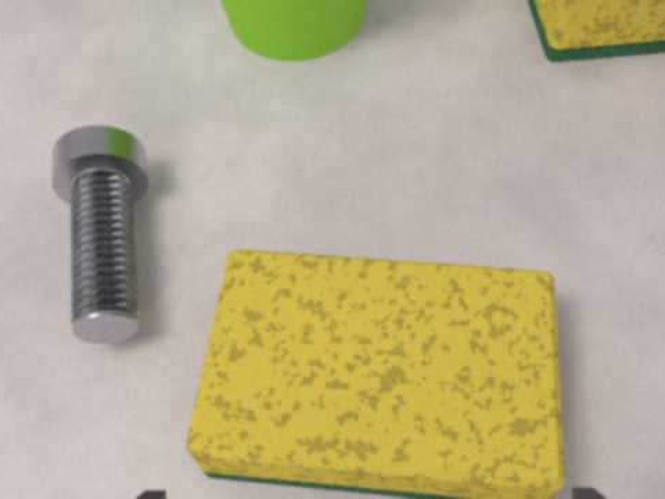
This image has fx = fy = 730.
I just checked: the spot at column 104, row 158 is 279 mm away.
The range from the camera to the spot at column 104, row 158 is 279 mm.
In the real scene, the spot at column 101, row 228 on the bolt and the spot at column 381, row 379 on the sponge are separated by 119 mm, point to point.
